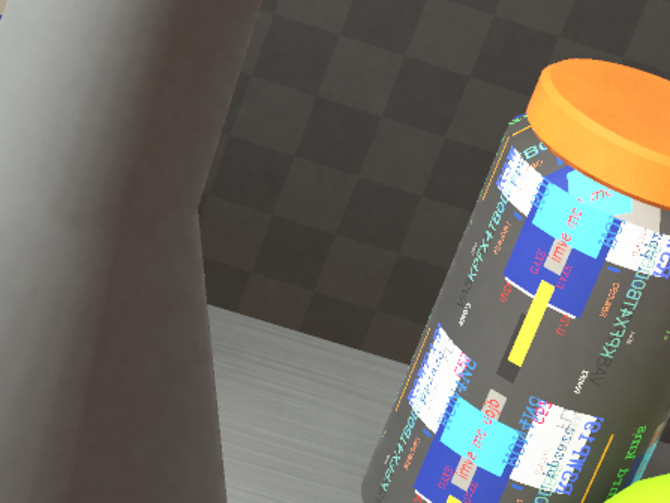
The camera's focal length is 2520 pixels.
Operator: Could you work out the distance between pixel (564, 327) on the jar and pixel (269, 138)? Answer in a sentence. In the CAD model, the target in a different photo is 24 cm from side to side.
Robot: It's about 22.5 cm.
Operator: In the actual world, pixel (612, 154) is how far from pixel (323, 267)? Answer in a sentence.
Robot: I get 25.1 cm.
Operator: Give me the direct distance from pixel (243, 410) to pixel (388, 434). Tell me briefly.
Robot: ~6.5 cm
